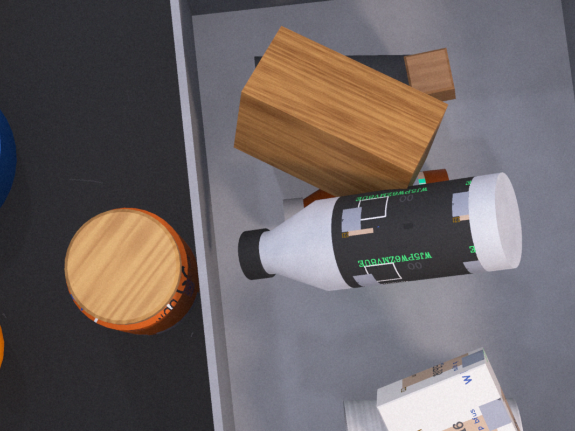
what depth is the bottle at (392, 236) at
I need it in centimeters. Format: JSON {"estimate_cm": 76.6}
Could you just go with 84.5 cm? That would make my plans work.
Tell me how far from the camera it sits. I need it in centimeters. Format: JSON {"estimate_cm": 76.6}
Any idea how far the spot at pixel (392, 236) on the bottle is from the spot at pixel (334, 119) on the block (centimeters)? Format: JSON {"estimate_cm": 7.4}
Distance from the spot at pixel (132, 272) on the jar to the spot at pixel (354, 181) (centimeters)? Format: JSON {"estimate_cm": 13.9}
